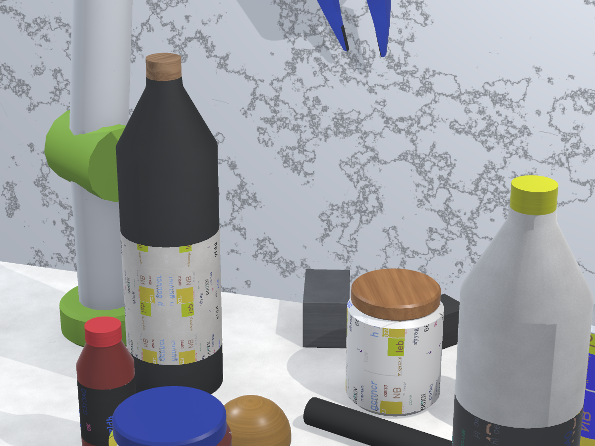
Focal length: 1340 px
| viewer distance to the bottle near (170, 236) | 1.146 meters |
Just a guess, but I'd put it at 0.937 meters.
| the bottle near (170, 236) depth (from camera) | 1.146 meters |
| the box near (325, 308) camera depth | 1.291 meters |
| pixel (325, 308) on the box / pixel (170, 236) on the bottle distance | 0.211 meters |
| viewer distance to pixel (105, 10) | 1.2 meters |
